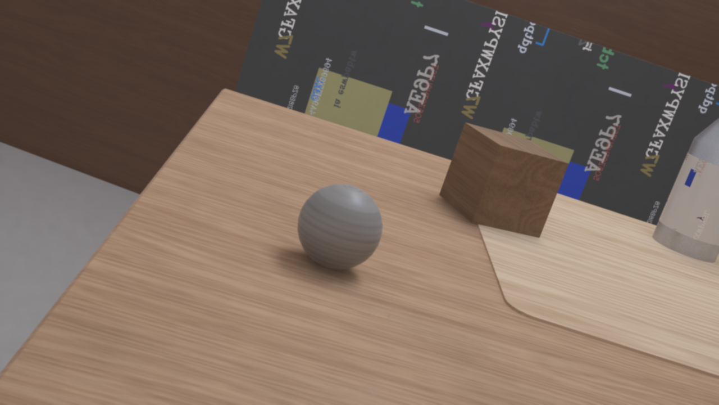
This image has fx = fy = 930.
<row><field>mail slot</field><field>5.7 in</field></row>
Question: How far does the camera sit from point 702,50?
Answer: about 114.9 in

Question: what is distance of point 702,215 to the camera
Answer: about 28.3 in

